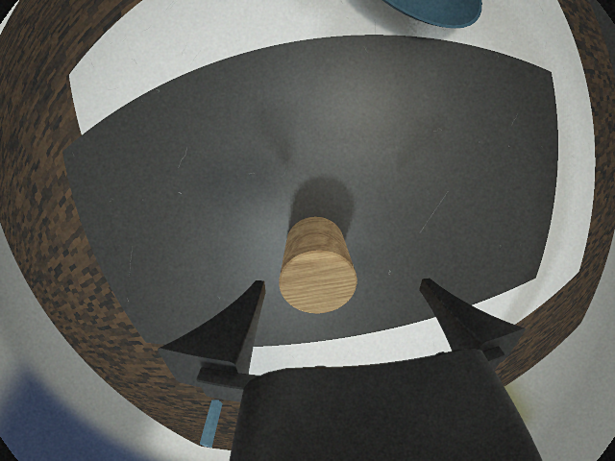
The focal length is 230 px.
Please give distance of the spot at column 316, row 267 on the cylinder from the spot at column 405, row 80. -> 16.6cm.
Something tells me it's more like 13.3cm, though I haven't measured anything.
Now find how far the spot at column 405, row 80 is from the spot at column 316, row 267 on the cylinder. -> 16.6cm.
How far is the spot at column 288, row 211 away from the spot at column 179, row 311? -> 19cm.
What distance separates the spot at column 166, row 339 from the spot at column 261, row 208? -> 25.4cm.
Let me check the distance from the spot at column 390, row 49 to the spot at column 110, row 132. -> 27.7cm.
